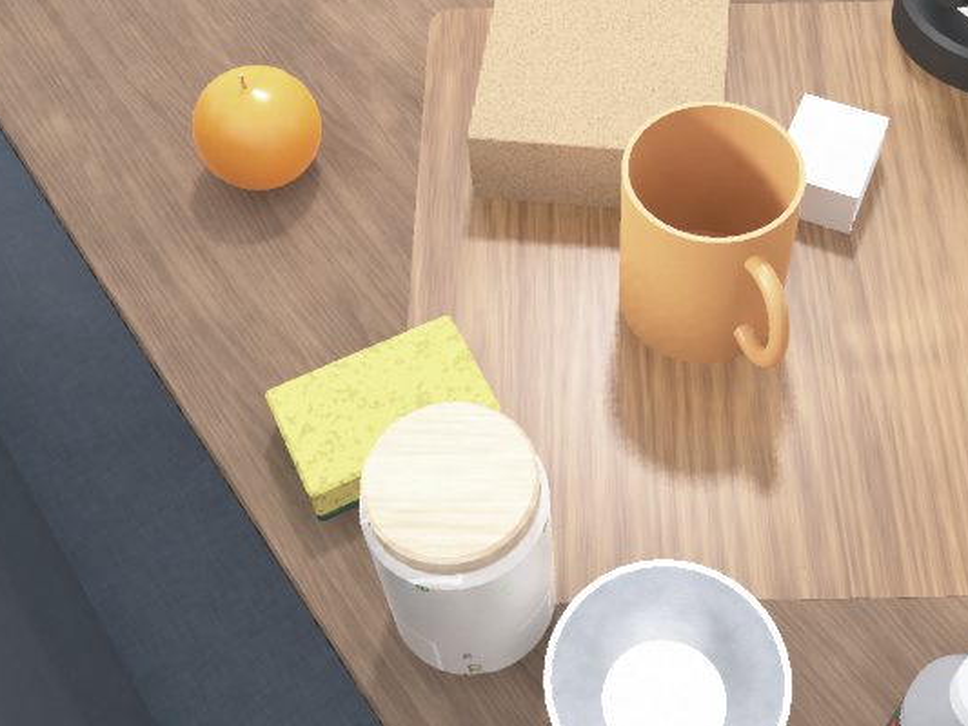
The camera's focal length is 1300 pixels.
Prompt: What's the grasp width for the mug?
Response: 0.085 m

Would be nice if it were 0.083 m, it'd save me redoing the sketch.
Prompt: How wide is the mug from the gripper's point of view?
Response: 0.085 m

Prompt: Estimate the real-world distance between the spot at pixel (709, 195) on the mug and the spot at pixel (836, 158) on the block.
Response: 0.081 m

